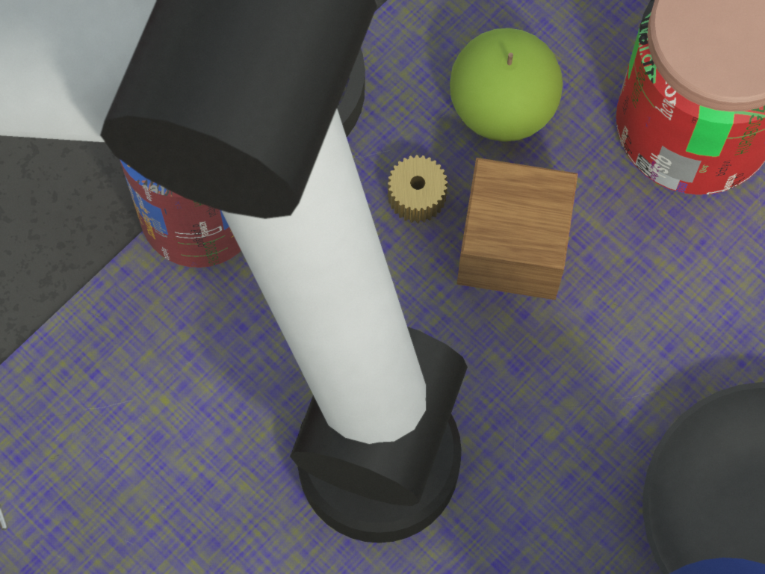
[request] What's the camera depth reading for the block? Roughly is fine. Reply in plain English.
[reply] Measured from the camera, the block is 1.02 m away.
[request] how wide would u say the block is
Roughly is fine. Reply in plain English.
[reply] In reality, the block is 0.05 m wide.
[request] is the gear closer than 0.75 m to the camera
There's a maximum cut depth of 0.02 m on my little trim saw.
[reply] no
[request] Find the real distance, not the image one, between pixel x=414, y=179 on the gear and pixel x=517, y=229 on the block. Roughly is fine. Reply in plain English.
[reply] Straight-line distance, pixel x=414, y=179 on the gear to pixel x=517, y=229 on the block: 0.08 m.
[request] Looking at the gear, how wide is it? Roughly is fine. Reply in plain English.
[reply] The true width of the gear is 0.03 m.
